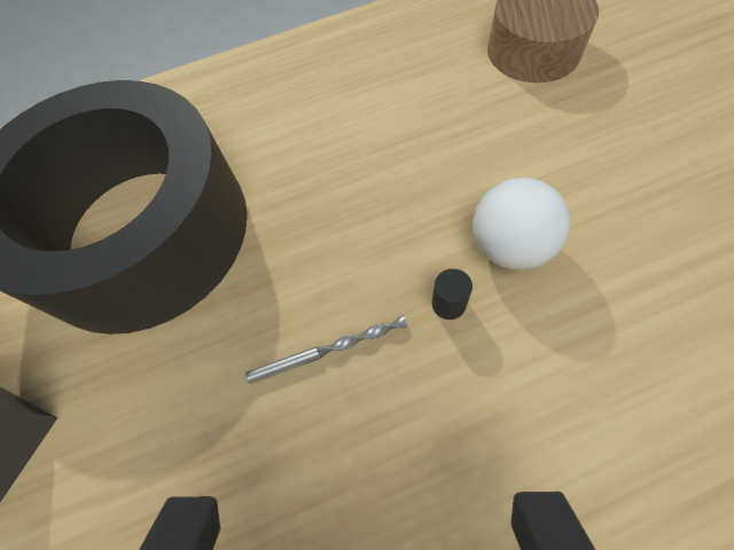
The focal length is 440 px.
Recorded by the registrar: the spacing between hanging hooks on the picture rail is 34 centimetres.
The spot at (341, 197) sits 23.2 centimetres from the camera.
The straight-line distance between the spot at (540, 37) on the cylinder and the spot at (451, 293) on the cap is 15.6 centimetres.
